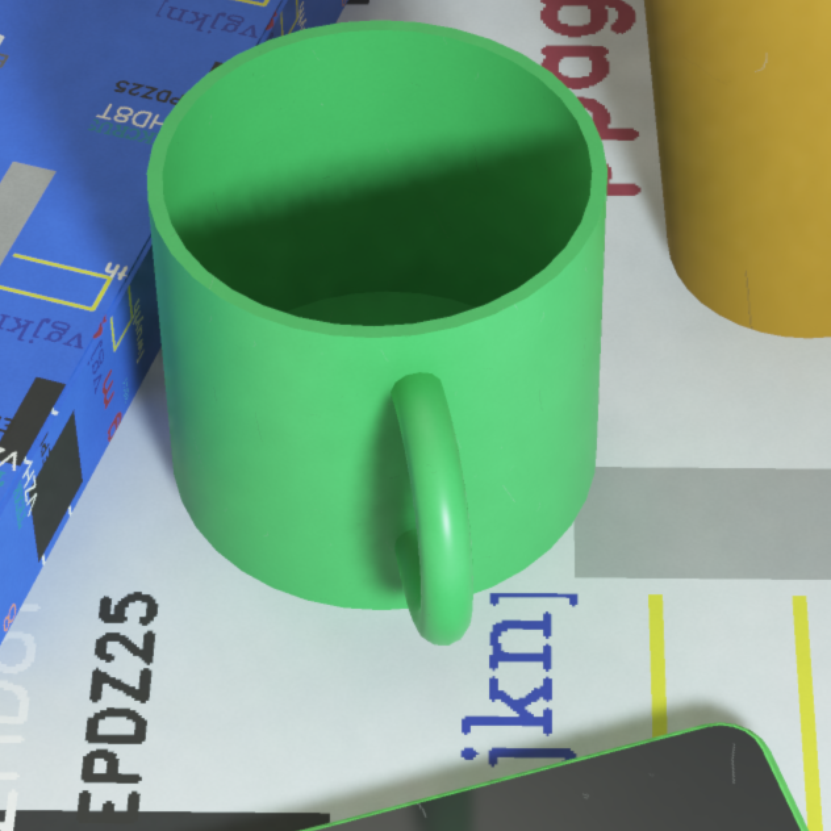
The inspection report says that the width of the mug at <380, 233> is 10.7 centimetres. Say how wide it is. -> 10.7 centimetres
